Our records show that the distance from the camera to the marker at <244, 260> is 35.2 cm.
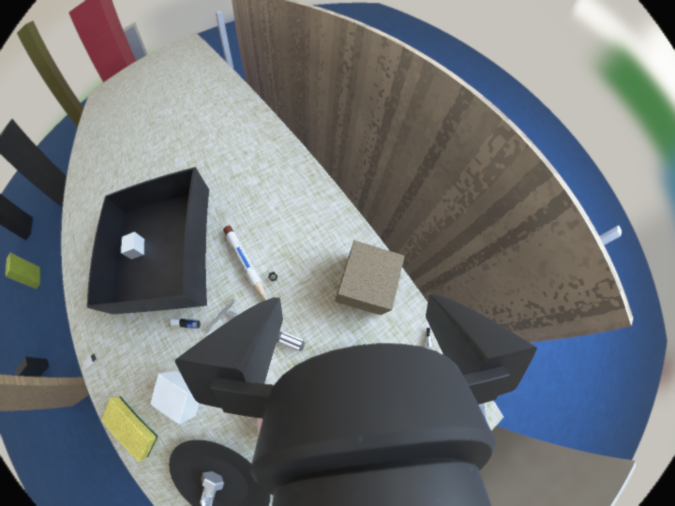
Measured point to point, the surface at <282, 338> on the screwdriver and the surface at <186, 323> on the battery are 15.5 cm apart.
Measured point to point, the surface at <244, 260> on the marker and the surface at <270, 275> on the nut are 4.6 cm apart.
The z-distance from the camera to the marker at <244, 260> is 35.2 cm.
